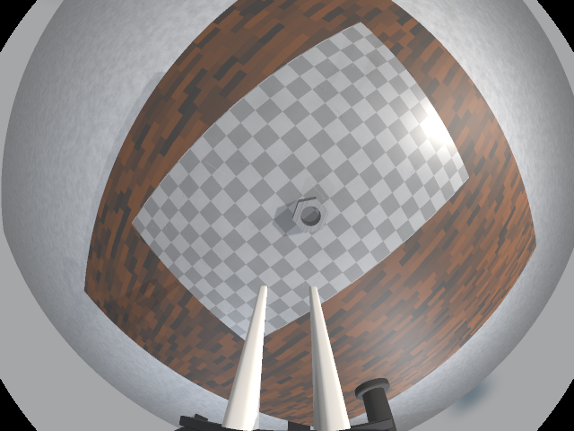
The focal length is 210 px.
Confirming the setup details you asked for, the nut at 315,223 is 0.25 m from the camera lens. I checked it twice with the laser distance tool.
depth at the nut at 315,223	0.25 m.
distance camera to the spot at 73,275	1.097 m.
